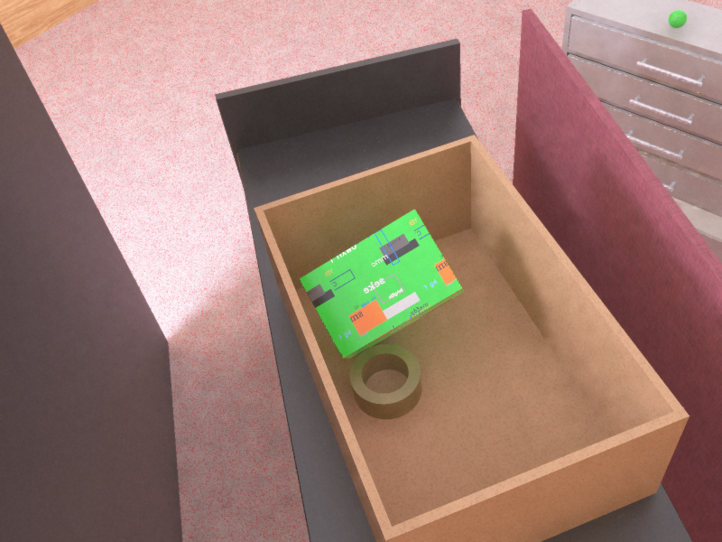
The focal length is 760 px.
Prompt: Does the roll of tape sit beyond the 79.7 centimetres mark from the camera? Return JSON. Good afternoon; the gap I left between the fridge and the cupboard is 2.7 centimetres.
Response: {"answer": true}

